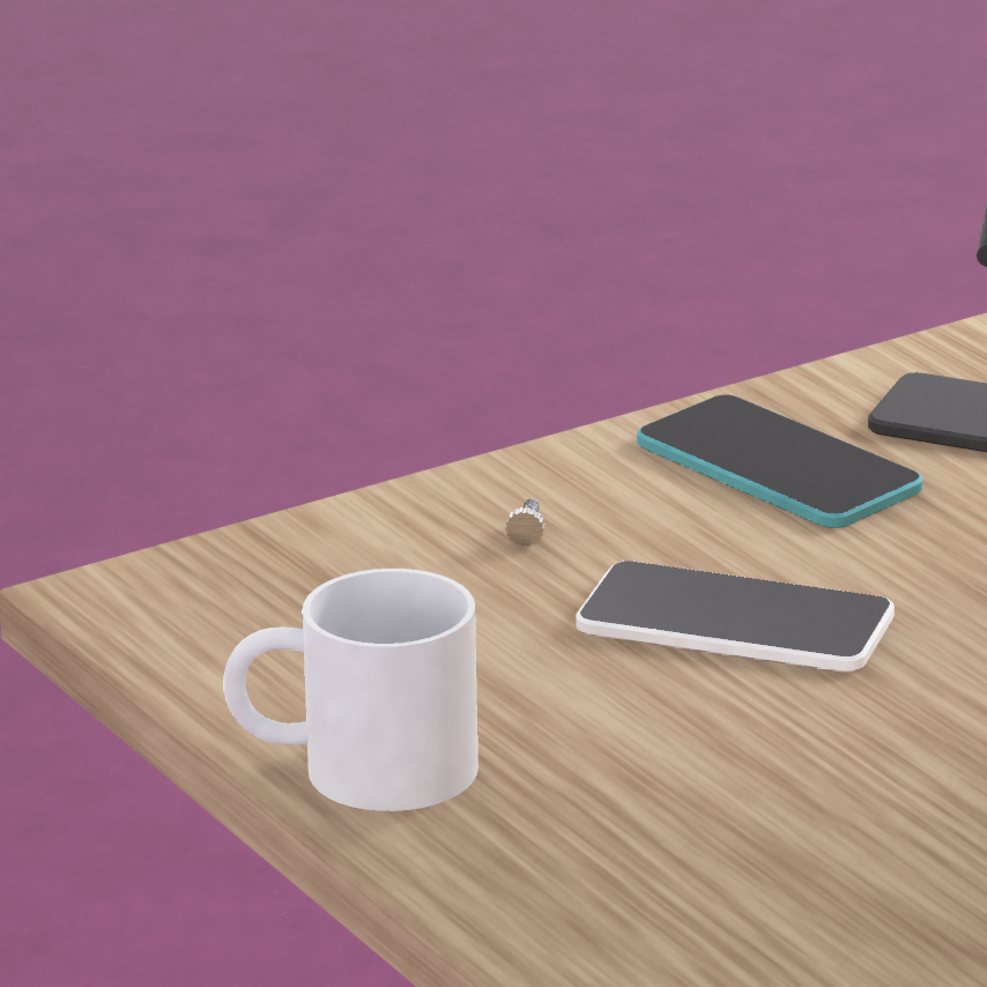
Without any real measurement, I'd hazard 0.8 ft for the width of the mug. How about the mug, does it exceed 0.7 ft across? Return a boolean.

false

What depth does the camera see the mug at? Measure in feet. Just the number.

7.1

